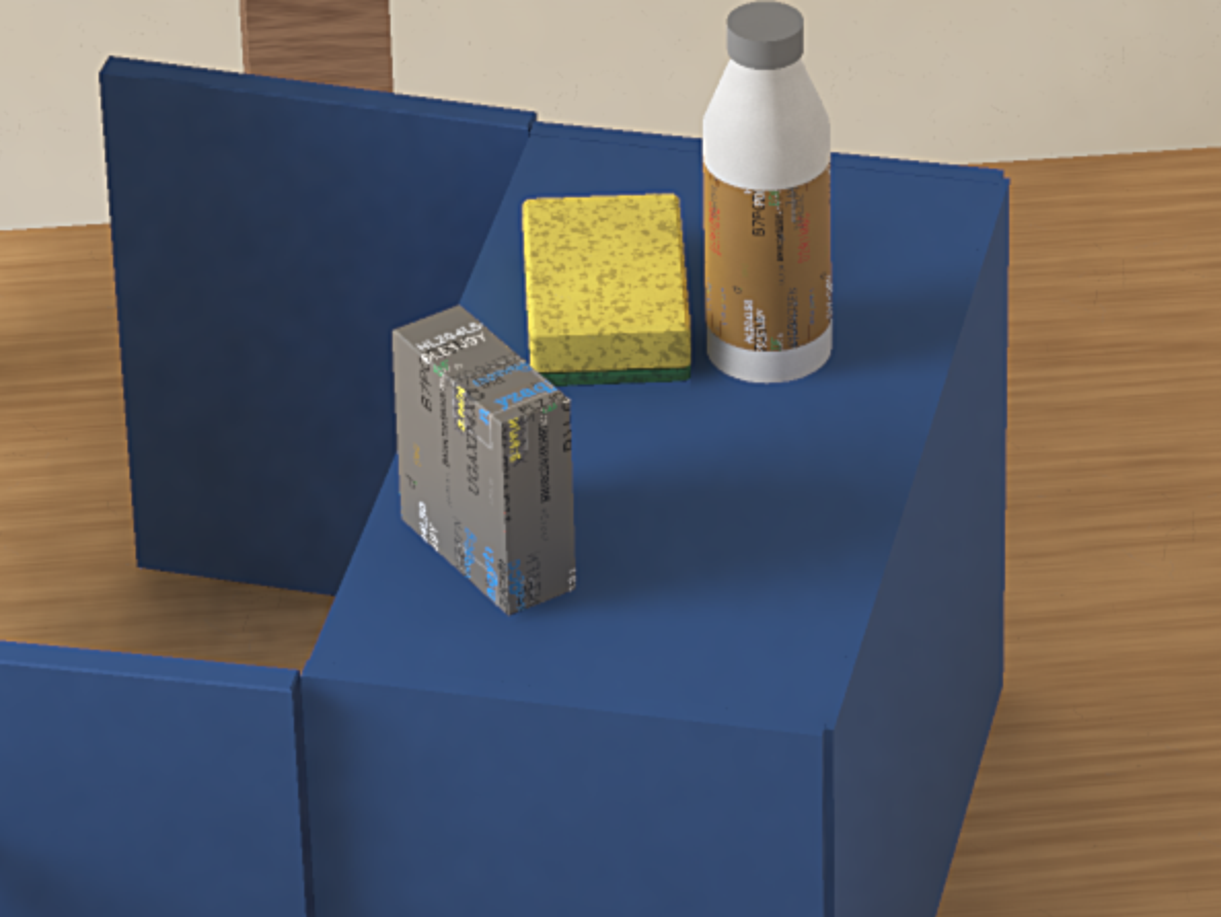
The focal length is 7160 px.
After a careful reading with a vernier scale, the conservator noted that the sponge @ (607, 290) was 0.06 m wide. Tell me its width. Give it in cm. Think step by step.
True span = 6.0 cm (given)
So the width is 6.0 cm.
